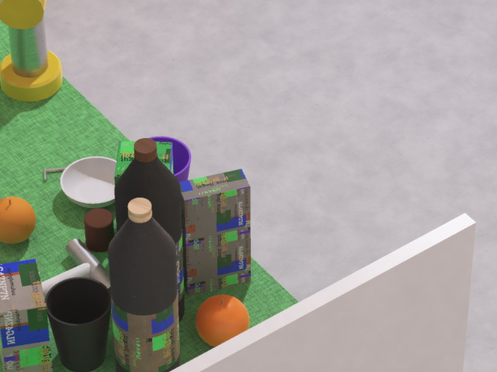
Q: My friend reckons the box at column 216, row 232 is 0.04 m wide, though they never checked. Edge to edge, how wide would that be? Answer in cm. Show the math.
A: Depth ≈ 317.6 cm
Endpoints: (183, 233), (250, 230)
Size in pixels = √((250 - 183)² + (233 - 230)²) = 67 px
Focal length ≈ 2310 px
Physical size = depth · size in pixels / focal length = 317.6 · 67 / 2310 = 9.2 cm
